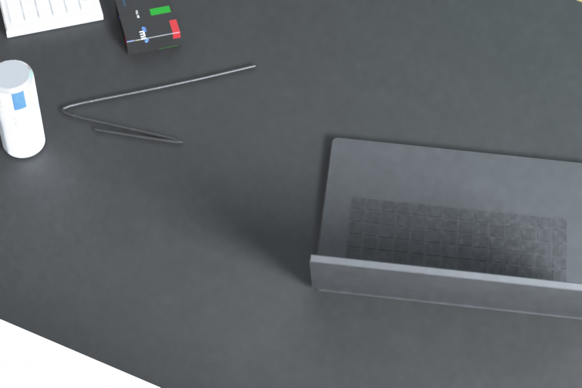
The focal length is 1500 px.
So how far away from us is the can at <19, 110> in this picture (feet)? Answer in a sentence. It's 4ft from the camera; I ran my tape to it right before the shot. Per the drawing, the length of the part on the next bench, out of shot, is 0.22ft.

No need to estimate: it's 4ft.

